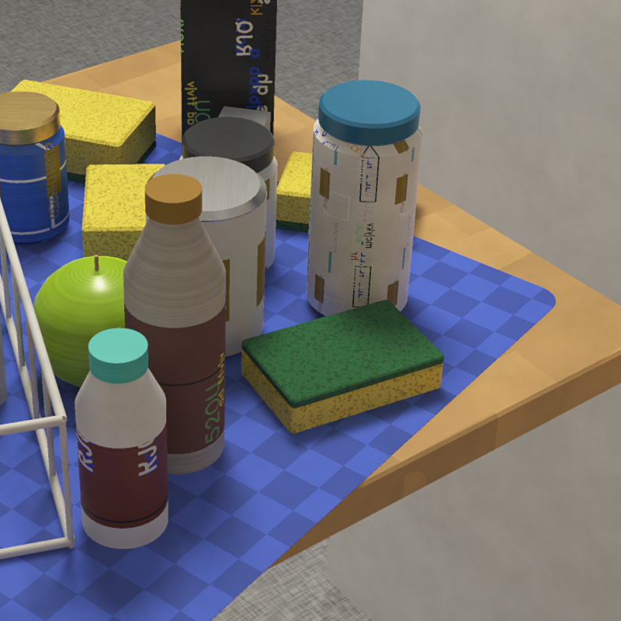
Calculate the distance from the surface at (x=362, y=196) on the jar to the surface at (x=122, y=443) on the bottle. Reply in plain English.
The Euclidean distance from the surface at (x=362, y=196) on the jar to the surface at (x=122, y=443) on the bottle measures 24.5 cm.

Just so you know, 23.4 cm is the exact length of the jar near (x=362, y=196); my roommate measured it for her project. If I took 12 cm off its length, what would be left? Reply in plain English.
That comes to 11.4 cm.

